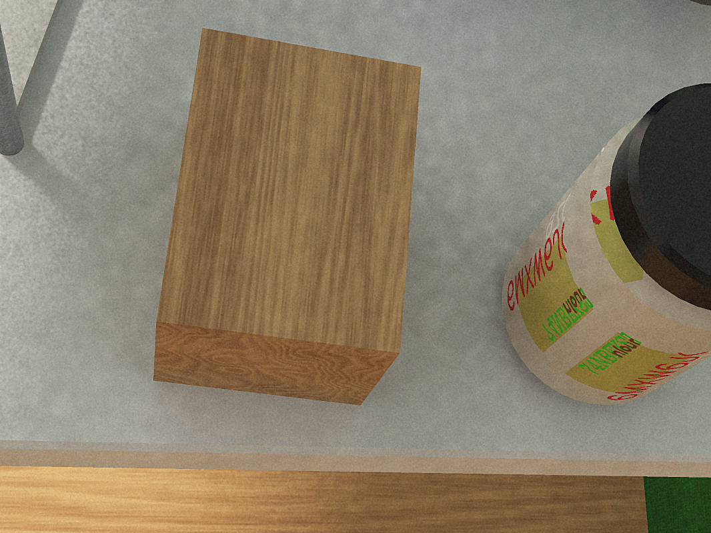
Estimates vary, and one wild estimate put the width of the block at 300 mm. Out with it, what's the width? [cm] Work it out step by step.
Distance ~ 29.8 cm
Edges: (175, 203), (408, 231)
Apparent span = sqrt((408 - 175)**2 + (231 - 203)**2) = 235 px
Focal length ~ 1150 px
True span = distance * apparent span / focal length = 29.8 * 235 / 1150 = 6.1 cm
